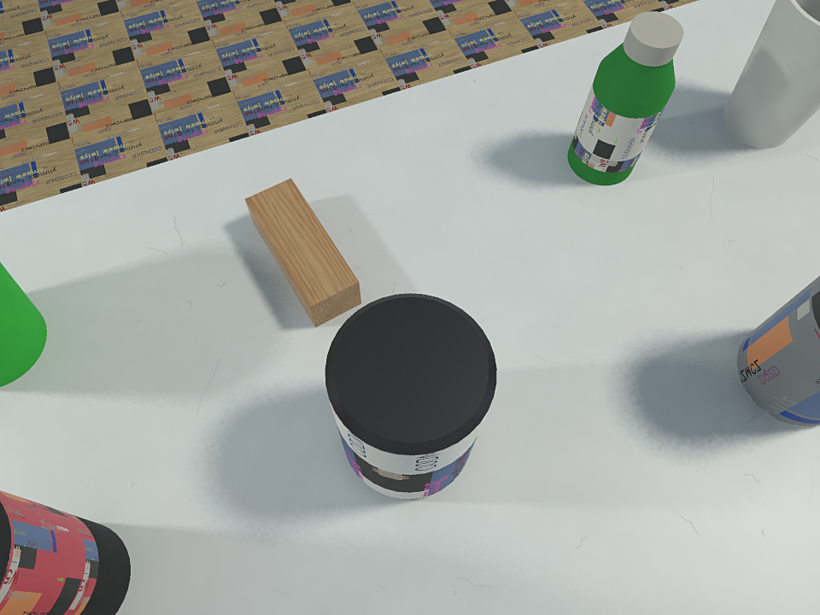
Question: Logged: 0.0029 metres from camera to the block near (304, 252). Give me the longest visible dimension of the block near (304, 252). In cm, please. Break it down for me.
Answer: 0.0029 metres can't be right, so I'll go by the picture.
Depth ≈ 40.0 cm
Edges: (267, 188), (342, 313)
Size in the image = √((342 − 267)² + (313 − 188)²) = 146 px
Focal length ≈ 630 px
Actual size = depth × size in the image / focal length = 40.0 × 146 / 630 = 9.3 cm
